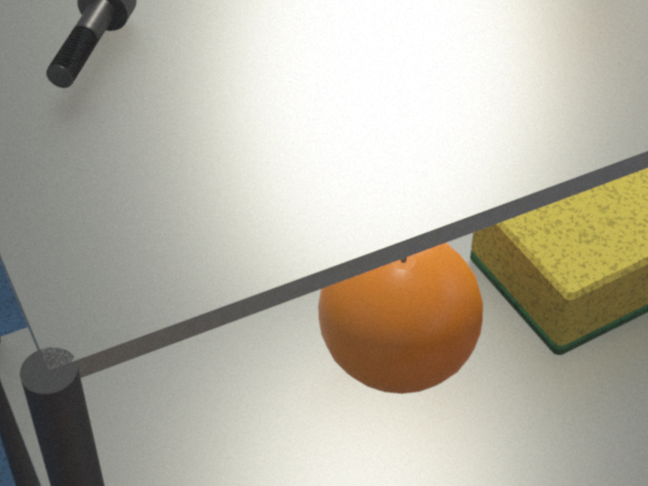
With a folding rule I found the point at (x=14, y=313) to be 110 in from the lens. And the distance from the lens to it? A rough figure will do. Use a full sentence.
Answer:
The point at (x=14, y=313) is at a depth of 110 in.
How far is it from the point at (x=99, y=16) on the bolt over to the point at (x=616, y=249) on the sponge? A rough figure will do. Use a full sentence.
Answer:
The 3D distance between the point at (x=99, y=16) on the bolt and the point at (x=616, y=249) on the sponge comes to 13 in.
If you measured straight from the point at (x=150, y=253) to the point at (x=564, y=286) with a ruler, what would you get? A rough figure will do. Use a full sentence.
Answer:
As the crow flies, the point at (x=150, y=253) to the point at (x=564, y=286) is 13 in.
